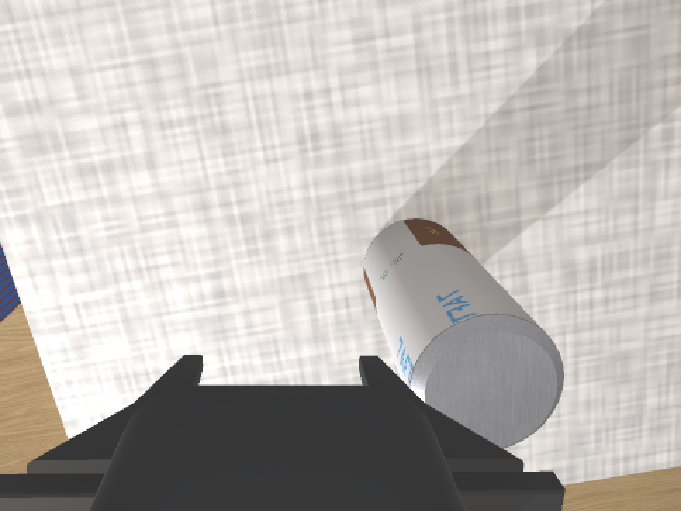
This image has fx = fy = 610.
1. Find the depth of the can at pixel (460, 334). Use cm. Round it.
20cm
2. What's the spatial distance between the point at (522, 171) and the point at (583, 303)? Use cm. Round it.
9cm
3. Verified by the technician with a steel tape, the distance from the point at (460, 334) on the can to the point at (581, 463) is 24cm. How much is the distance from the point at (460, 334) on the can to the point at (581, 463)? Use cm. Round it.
24cm
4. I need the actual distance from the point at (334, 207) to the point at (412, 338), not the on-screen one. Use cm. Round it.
12cm
